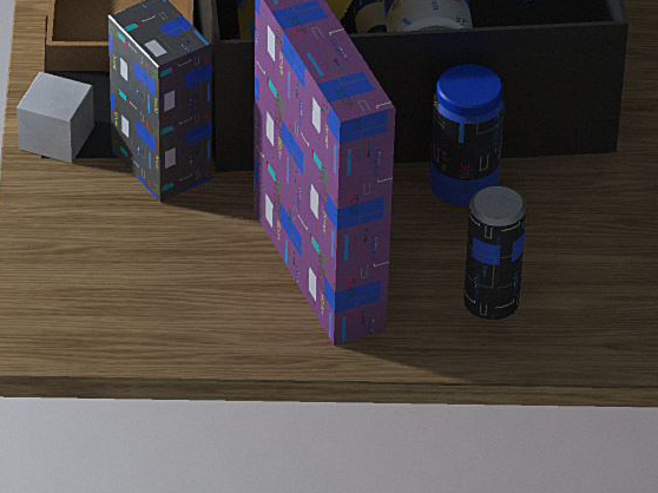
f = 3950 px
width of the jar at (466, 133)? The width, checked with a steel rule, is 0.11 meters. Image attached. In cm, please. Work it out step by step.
Actual size = 11.0 cm (given)
Answer: 11.0 cm
